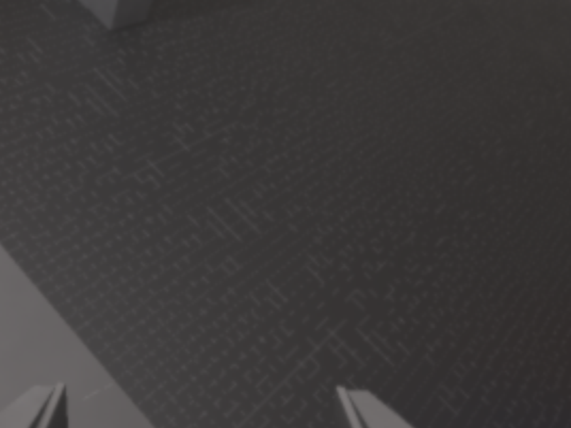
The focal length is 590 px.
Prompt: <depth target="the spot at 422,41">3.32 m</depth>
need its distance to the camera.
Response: 3.32 m

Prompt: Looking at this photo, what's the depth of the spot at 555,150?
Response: 3.15 m

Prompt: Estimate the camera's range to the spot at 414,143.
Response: 2.67 m

